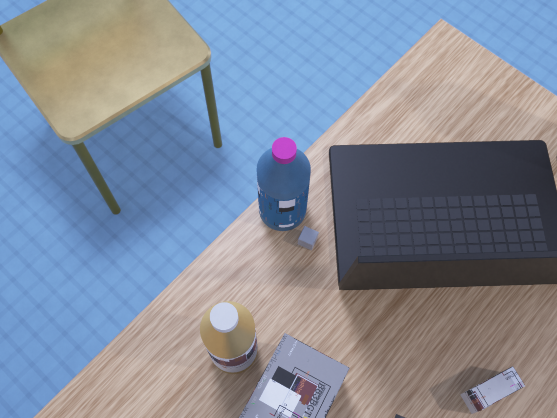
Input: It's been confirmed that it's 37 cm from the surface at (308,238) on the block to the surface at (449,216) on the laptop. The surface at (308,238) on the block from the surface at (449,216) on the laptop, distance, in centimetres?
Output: 37 cm
